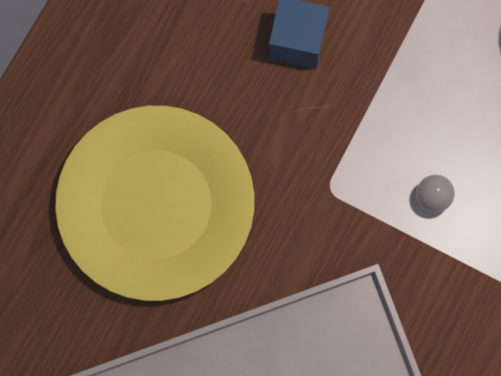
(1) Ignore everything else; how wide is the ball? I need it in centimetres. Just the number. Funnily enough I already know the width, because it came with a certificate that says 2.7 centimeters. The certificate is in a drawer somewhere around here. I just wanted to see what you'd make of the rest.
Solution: 2.7
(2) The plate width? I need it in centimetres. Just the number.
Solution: 14.3
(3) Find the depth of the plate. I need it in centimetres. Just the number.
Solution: 86.5
